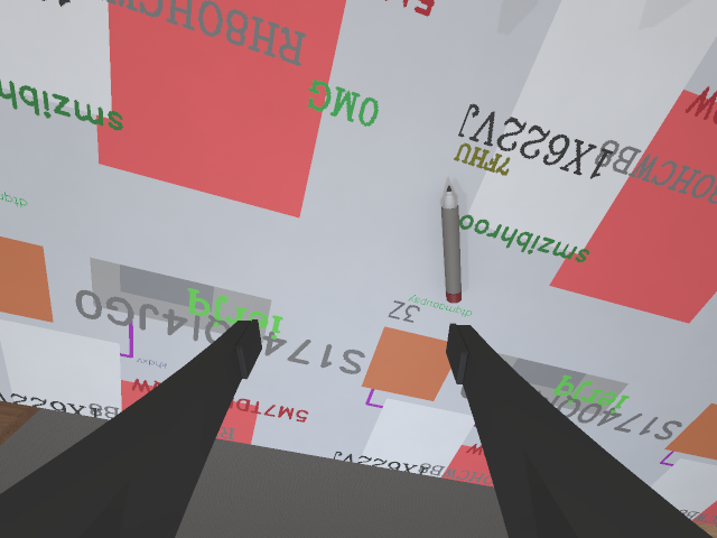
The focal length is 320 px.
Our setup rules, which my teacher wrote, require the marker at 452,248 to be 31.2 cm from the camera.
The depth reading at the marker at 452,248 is 24.6 cm.
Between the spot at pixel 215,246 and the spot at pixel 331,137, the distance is 12.7 cm.
